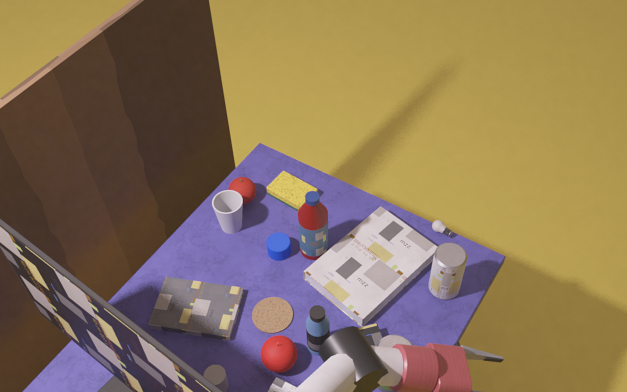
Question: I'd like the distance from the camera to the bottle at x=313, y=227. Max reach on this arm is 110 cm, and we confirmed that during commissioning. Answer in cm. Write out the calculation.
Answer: Real size ~ 6.2 cm
Opposite edges: (298, 225), (327, 225)
Size in pixels = 327 - 298 = 29 px
Focal length ~ 700 px
Distance = focal length * real size / size in pixels = 700 * 6.2 / 29 = 149.7 cm
